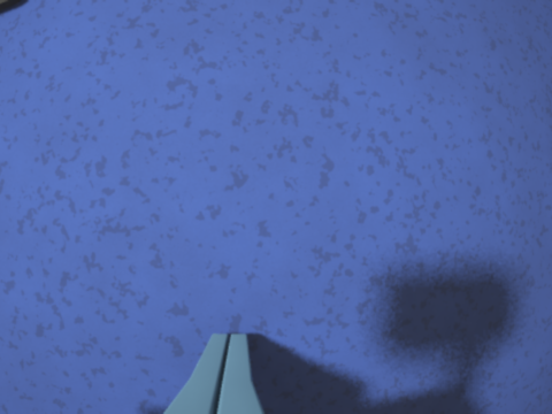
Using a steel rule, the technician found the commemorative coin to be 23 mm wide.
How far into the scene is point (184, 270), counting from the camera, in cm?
11.5 centimeters.

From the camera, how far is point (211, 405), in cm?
6.8 centimeters.

